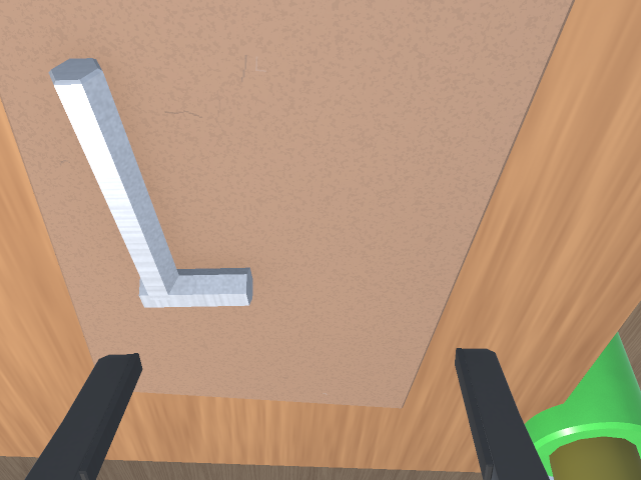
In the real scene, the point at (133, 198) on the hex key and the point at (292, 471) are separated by 226.3 cm, point to point.
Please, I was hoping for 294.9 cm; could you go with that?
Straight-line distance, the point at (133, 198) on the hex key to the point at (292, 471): 226.3 cm.
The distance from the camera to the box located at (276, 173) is 12.4 cm.
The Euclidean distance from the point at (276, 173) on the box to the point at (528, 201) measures 16.4 cm.
